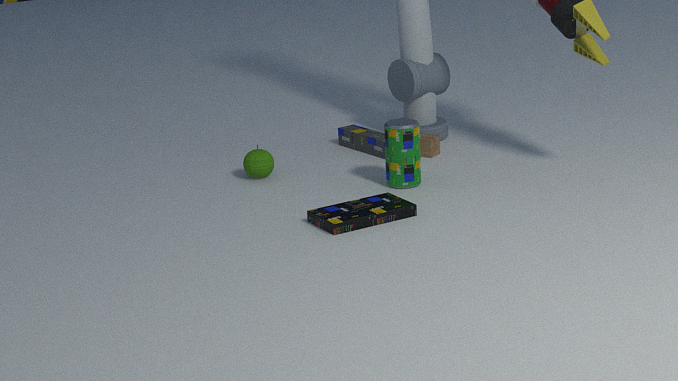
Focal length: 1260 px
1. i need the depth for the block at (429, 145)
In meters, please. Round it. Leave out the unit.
2.6
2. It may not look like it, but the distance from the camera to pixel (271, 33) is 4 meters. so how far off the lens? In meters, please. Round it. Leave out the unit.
4
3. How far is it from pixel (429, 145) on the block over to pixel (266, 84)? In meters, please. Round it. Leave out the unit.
0.9
